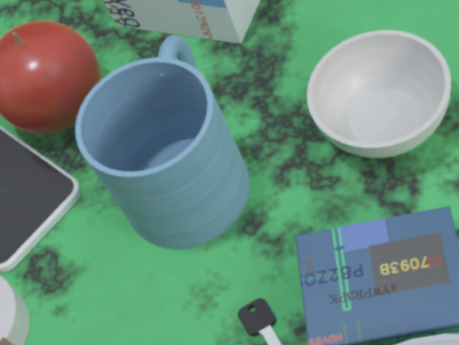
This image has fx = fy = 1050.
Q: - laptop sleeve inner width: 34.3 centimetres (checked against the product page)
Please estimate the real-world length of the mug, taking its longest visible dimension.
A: 11.1 centimetres
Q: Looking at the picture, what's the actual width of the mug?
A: 7.4 centimetres
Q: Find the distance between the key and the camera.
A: 57.6 centimetres
